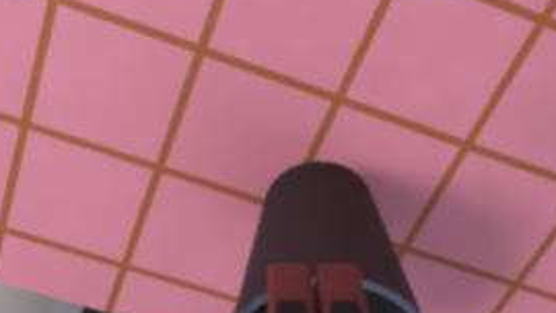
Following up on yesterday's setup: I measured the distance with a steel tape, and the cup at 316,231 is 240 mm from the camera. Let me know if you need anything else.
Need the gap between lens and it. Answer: I'll go with the given 240 mm.
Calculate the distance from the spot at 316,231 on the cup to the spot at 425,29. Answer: It comes to 89 mm.
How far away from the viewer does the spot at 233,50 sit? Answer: It's 268 mm away.
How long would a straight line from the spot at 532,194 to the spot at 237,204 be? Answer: 129 mm
